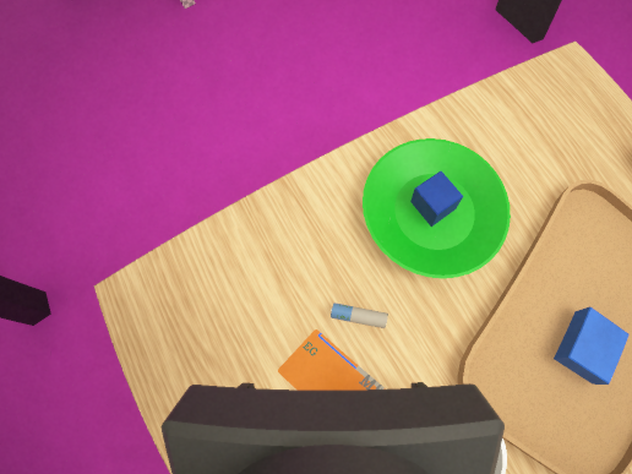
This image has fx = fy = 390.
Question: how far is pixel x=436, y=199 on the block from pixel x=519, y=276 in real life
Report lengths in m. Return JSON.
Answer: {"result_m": 0.108}

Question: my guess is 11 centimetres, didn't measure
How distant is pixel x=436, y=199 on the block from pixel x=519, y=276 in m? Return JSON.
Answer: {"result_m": 0.108}

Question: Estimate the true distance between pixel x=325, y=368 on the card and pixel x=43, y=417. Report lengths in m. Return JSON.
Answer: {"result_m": 1.422}

